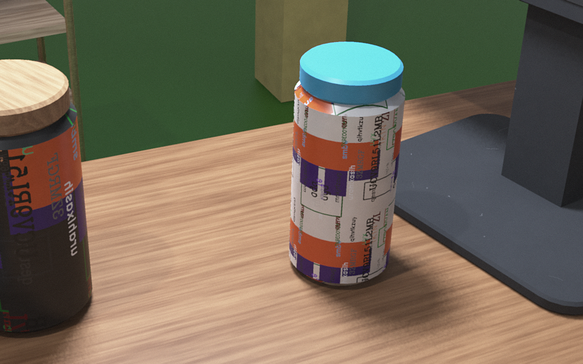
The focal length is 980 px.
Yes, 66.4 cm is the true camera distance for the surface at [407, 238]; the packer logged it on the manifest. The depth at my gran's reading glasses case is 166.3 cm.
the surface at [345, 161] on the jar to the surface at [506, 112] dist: 31.5 cm
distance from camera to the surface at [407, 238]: 66.4 cm
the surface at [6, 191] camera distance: 51.2 cm
